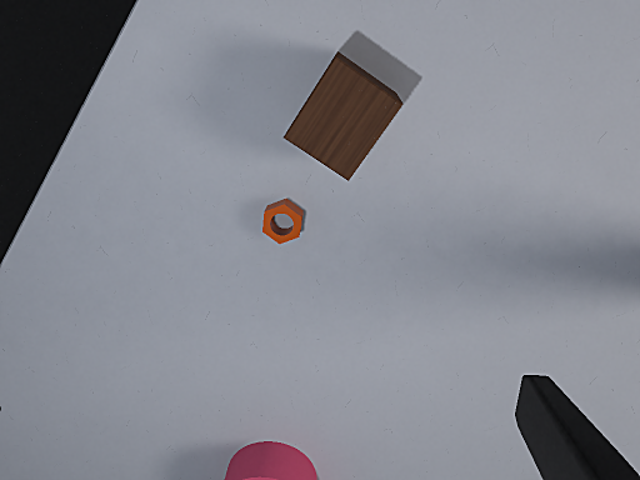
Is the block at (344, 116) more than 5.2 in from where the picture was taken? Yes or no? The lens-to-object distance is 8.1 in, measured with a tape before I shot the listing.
yes
